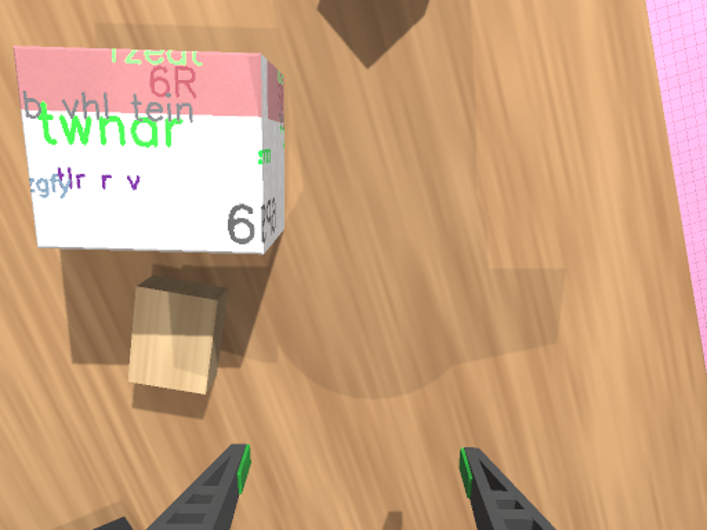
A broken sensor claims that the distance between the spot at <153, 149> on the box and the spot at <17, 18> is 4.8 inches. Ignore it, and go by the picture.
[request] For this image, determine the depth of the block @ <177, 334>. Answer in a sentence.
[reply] Along the camera's viewing axis, the block @ <177, 334> is 7.5 inches out.
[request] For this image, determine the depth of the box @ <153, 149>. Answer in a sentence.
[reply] The depth of the box @ <153, 149> is 5.6 inches.
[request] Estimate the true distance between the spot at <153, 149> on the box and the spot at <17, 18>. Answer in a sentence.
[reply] The vector from the spot at <153, 149> on the box to the spot at <17, 18> has a length of 3.6 inches.
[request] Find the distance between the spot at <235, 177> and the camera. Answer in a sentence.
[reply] Measured from the camera, the spot at <235, 177> is 5.7 inches away.
